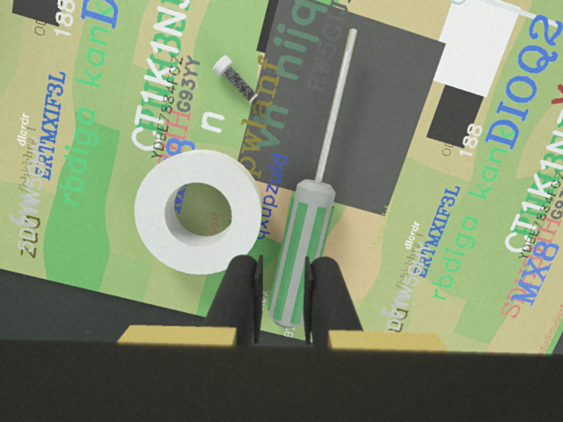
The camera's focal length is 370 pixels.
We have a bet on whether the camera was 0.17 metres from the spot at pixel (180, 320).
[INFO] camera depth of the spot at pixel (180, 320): 0.21 metres
